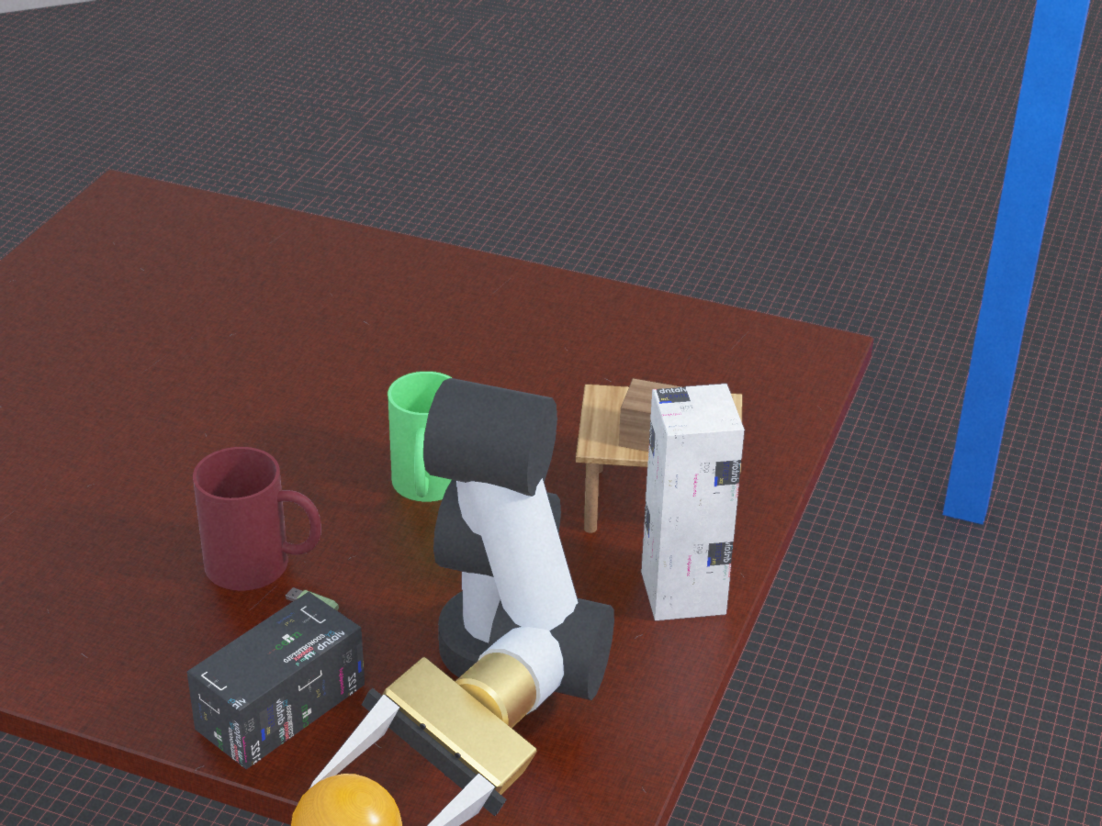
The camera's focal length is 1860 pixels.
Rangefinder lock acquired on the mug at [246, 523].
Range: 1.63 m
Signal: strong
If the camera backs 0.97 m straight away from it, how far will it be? That would be 2.6 m.
